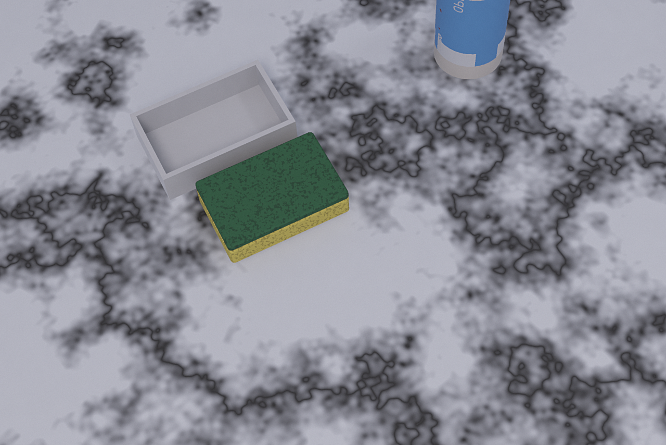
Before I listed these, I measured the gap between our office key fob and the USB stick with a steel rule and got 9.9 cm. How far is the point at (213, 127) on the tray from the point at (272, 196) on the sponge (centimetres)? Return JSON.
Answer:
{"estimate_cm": 8.8}
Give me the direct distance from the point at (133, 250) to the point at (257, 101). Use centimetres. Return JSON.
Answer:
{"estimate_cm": 14.4}
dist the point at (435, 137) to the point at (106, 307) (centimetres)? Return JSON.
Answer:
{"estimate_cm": 25.6}
